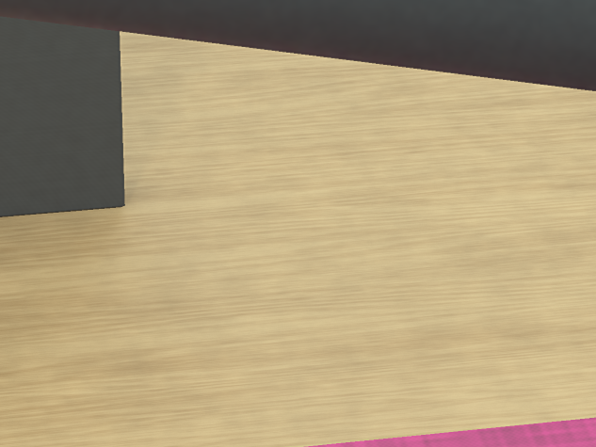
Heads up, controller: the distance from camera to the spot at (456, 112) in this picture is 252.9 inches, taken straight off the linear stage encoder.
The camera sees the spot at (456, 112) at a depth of 252.9 inches.
